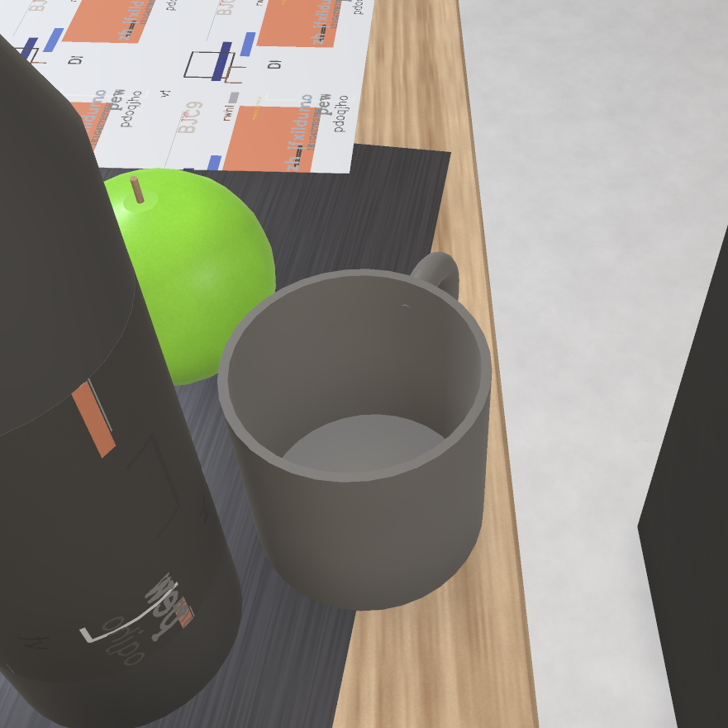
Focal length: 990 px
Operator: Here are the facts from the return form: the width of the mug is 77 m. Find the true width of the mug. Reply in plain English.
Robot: I think there's been a mix-up: it looks like 77 millimetres, not 77 m.
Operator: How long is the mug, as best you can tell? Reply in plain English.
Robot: My estimate is 111 millimetres.
